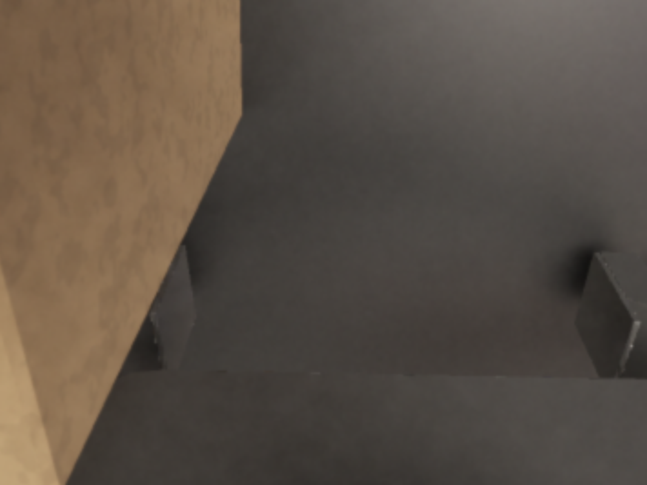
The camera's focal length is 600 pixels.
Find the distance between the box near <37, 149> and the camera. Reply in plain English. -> The z-distance from the camera to the box near <37, 149> is 48 millimetres.
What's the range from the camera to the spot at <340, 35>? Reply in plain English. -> The camera sees the spot at <340, 35> at a depth of 130 millimetres.
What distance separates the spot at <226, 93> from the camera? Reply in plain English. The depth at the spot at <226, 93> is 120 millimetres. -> The distance between the lens and the spot at <226, 93> is 120 millimetres.
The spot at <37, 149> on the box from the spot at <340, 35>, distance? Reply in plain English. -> The straight-line distance between the spot at <37, 149> on the box and the spot at <340, 35> is 94 millimetres.
